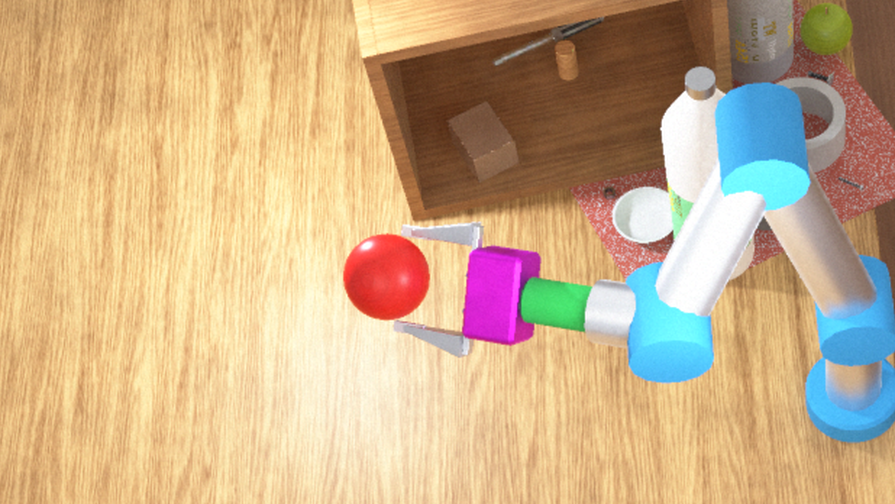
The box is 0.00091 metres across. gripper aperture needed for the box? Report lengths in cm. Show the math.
0.00091 metres can't be right, so I'll go by the picture.
Depth ≈ 232.0 cm
Opposite edges: (461, 153), (506, 128)
Span in pixels = sqrt((506 - 461)^2 + (153 - 128)^2) = 51 px
Focal length ≈ 2040 px
Real span = depth * span in pixels / focal length = 232.0 * 51 / 2040 = 5.8 cm
